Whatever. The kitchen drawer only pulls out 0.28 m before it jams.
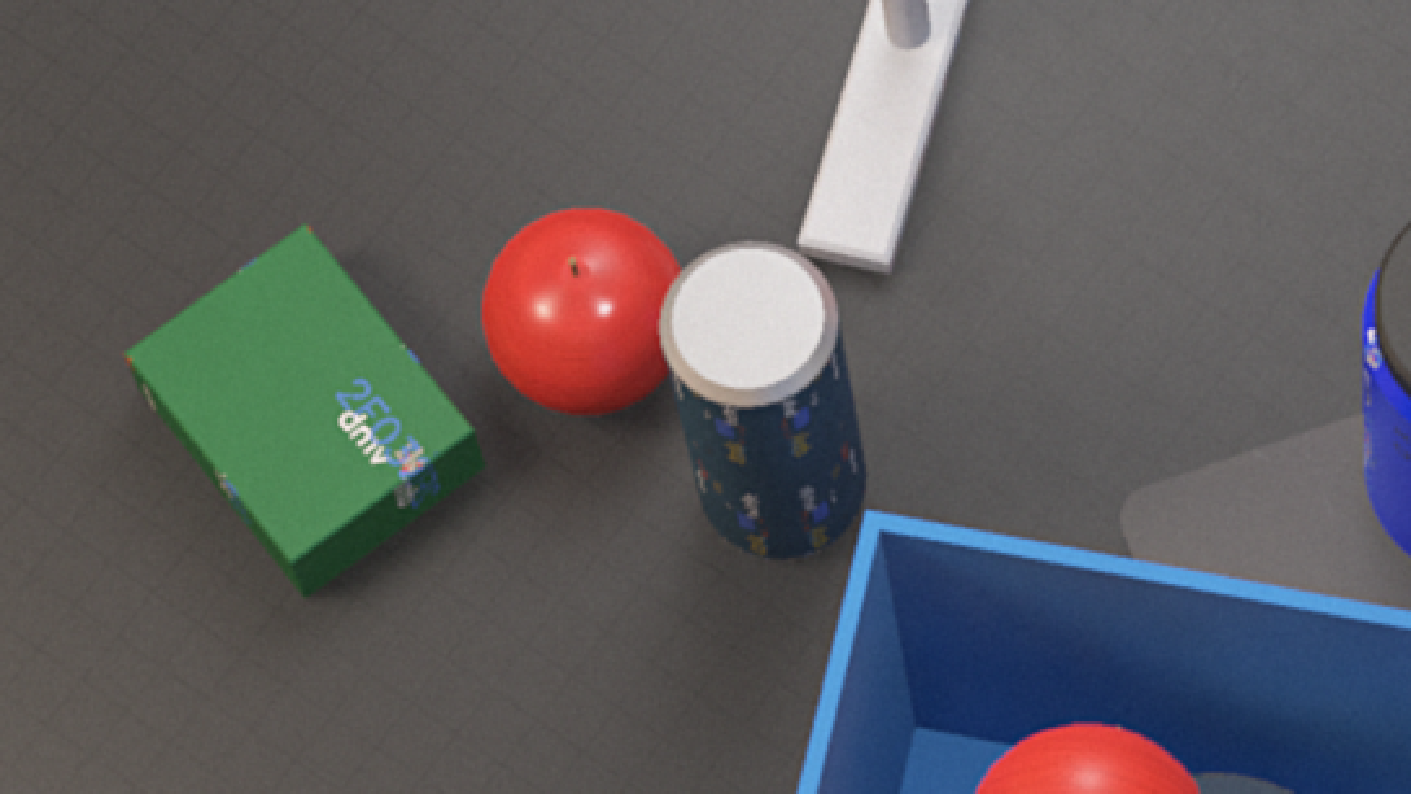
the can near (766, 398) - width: 0.05 m
